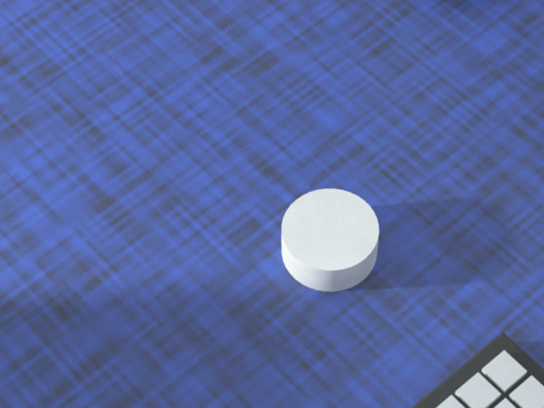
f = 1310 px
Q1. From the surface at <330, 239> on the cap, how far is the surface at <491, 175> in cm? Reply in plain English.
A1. Somewhere around 11.2 centimeters.

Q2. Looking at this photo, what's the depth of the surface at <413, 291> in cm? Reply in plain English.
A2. Its depth is about 70.7 centimeters.

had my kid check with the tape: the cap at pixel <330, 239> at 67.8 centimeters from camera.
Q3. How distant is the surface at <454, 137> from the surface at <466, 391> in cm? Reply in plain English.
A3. Straight line: 16.7 centimeters.

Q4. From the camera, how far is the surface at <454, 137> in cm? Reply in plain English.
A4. The depth is 74 centimeters.

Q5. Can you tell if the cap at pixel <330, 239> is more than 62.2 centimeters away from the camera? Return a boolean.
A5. True

